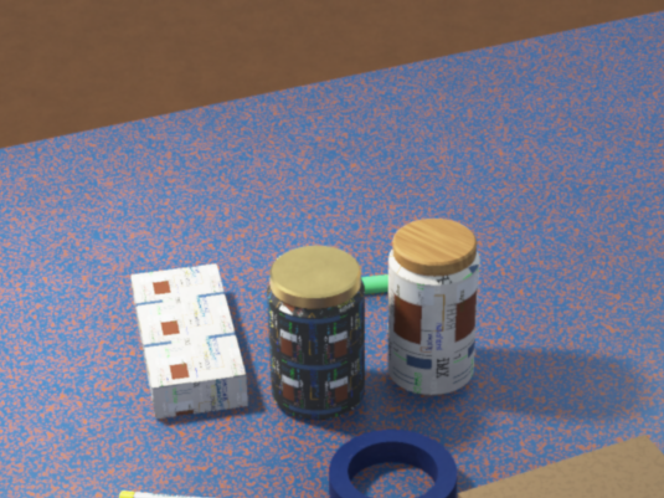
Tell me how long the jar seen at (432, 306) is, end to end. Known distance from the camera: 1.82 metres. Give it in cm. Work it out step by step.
Distance from the camera = 182.0 cm (given)
Edge pixels: (432, 394), (434, 219)
Apparent span = sqrt((434 - 432)**2 + (394 - 219)**2) = 175 px
Focal length ~ 1530 px
True span = distance from the camera * apparent span / focal length = 182.0 * 175 / 1530 = 20.8 cm
